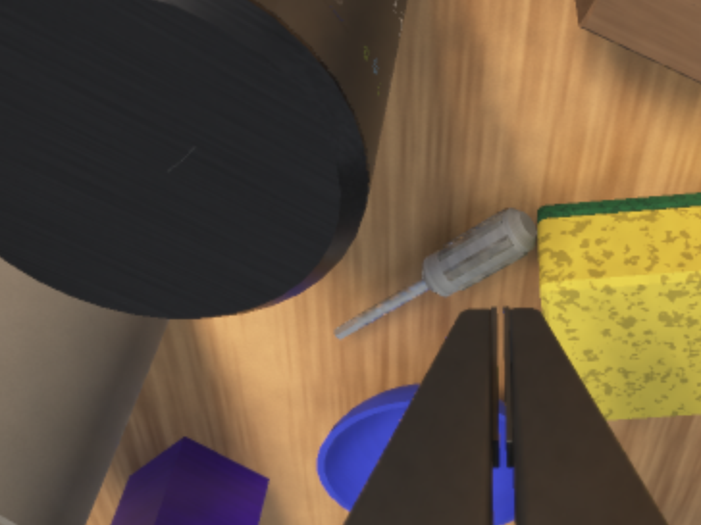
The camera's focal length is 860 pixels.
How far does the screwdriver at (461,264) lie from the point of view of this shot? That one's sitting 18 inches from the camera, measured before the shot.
According to the information above, 18 inches.
